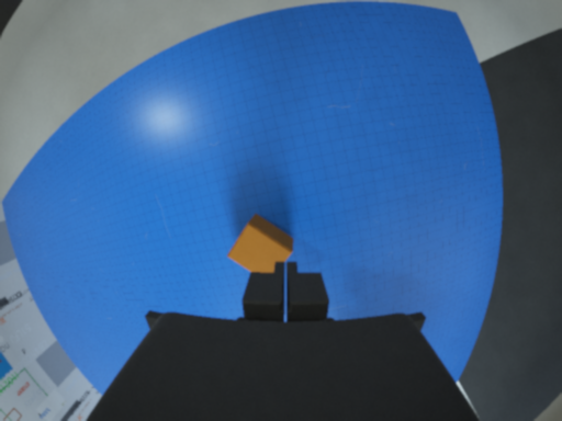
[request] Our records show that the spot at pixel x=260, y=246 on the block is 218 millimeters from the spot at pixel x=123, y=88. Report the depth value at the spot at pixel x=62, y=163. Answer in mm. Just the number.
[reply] 190
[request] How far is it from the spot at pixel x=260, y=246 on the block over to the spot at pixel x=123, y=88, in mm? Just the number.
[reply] 218
